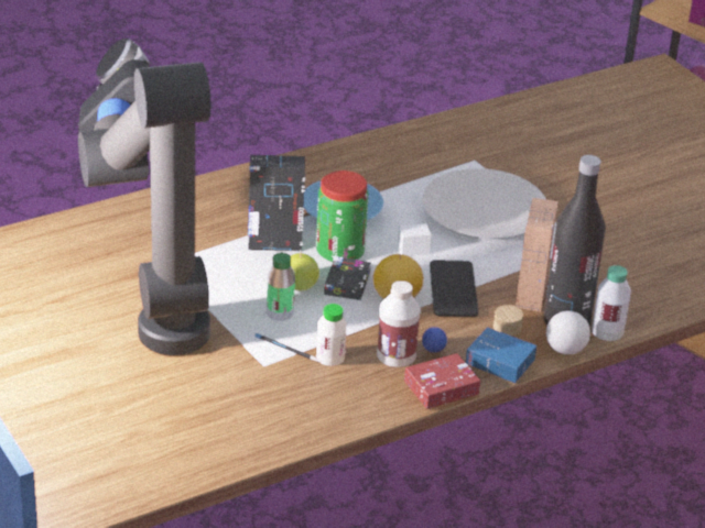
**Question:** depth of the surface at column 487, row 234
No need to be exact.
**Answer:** 3.1 metres.

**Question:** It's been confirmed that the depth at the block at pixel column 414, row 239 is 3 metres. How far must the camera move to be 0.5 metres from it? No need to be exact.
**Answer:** 2.5 metres.

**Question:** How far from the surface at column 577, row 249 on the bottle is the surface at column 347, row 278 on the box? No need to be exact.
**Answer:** 0.4 metres.

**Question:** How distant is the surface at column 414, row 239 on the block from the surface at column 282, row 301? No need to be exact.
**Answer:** 0.3 metres.

